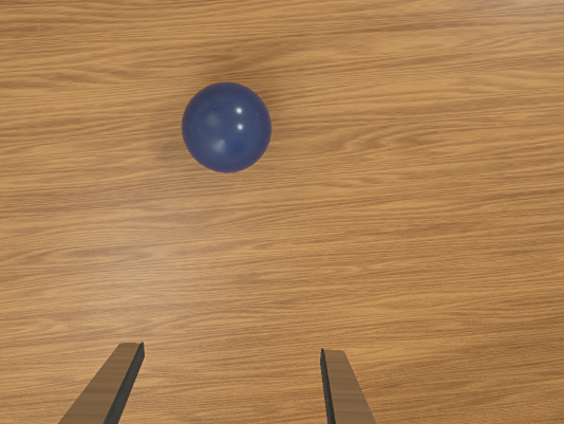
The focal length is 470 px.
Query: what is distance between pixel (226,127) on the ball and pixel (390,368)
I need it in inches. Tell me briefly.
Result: About 12.1in.
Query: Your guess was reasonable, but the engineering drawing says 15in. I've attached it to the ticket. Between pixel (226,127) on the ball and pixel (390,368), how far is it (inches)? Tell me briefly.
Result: It's 15in.
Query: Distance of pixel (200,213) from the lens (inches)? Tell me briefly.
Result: Depth: 19.7in.
